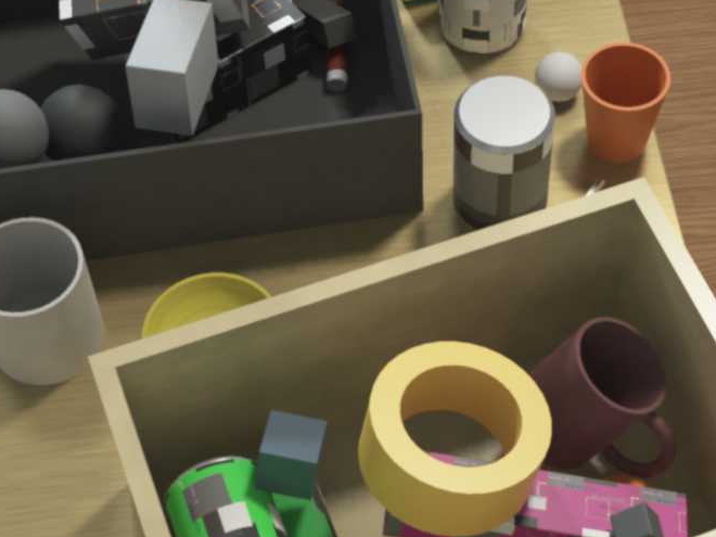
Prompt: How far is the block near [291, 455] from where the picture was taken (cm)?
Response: 104.7 centimeters.

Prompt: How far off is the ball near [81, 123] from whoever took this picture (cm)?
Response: 128.5 centimeters.

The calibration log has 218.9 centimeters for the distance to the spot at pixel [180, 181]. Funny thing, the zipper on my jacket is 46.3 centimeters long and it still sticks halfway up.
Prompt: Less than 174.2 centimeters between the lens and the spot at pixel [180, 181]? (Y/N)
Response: N.

